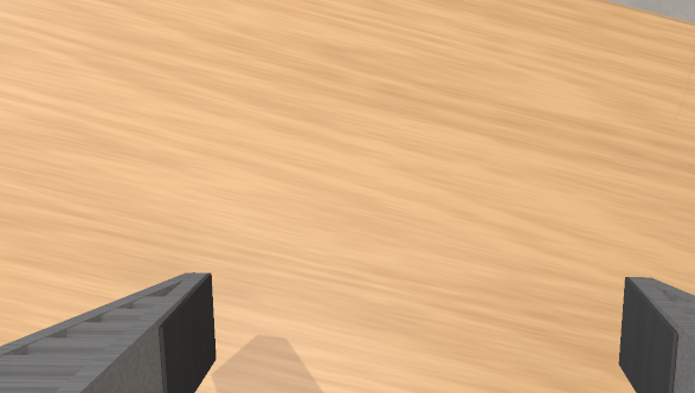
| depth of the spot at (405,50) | 15.3 centimetres |
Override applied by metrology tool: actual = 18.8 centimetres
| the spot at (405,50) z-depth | 18.8 centimetres |
